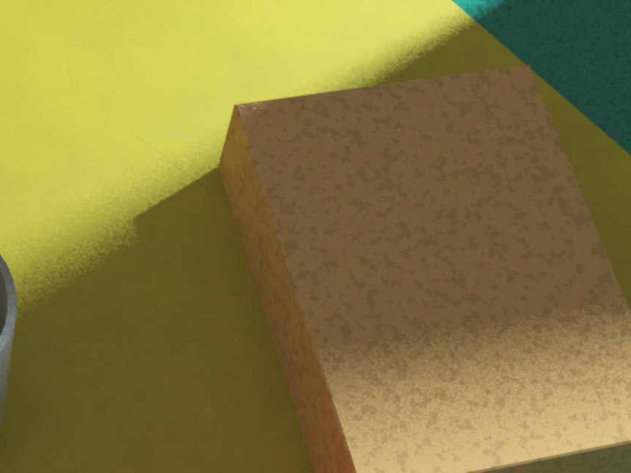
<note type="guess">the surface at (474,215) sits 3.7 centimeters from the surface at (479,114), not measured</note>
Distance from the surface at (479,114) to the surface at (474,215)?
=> 4.9 centimeters
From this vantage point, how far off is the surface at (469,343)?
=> 79.6 centimeters
